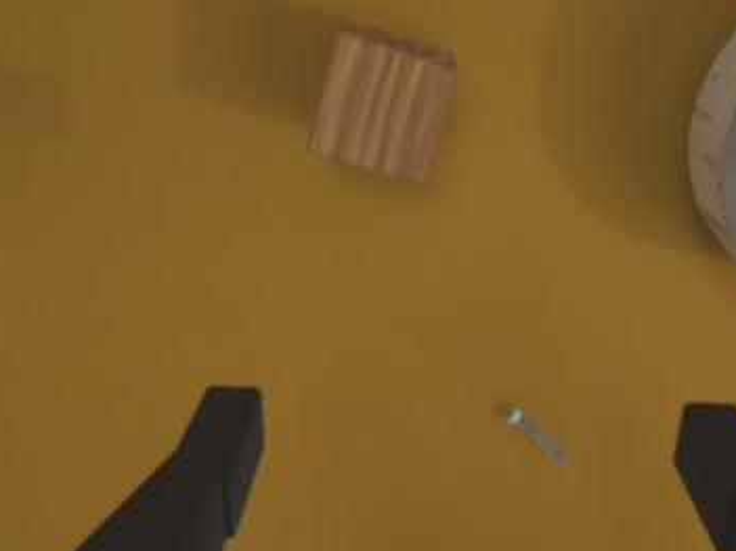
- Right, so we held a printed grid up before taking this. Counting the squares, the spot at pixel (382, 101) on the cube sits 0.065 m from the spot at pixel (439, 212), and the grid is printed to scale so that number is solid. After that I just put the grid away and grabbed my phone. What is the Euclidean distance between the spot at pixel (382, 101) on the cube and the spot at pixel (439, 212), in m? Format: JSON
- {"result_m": 0.065}
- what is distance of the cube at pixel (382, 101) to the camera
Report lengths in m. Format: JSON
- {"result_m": 0.254}
